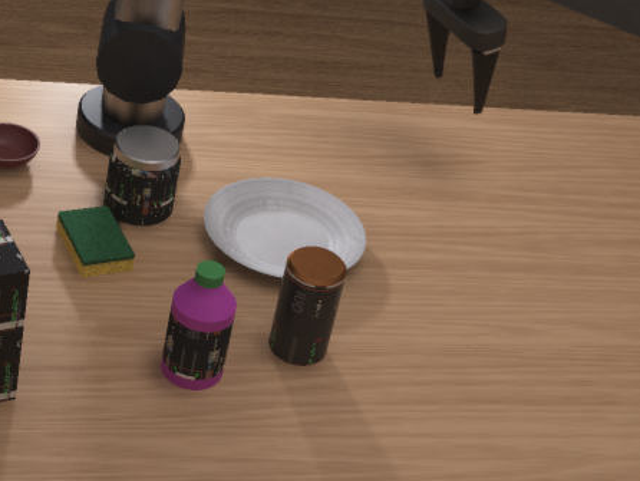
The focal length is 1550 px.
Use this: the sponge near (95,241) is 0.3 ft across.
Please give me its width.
0.3 ft
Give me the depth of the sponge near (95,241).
7.9 ft
